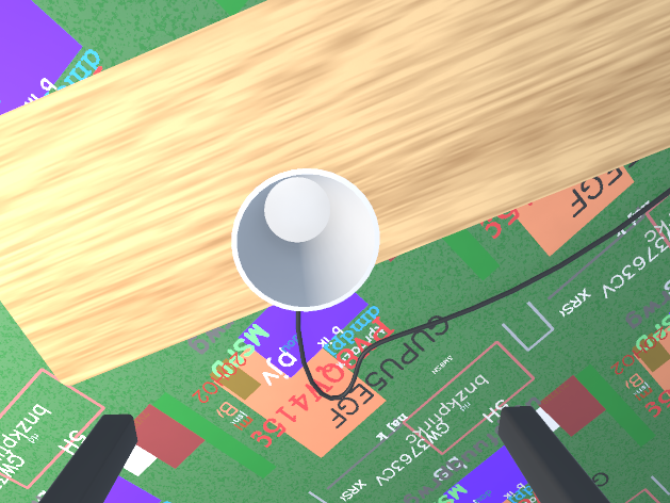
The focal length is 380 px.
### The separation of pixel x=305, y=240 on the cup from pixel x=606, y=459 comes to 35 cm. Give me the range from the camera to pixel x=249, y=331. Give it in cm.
Measured from the camera, pixel x=249, y=331 is 27.7 centimetres away.

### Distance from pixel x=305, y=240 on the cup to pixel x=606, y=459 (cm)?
The segment joining pixel x=305, y=240 on the cup and pixel x=606, y=459 has a length of 35 centimetres.

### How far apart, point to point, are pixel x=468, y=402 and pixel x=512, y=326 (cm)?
A string stretched from pixel x=468, y=402 to pixel x=512, y=326 would measure 7.4 centimetres.

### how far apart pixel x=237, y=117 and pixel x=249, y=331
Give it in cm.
The distance from pixel x=237, y=117 to pixel x=249, y=331 is 14.8 centimetres.

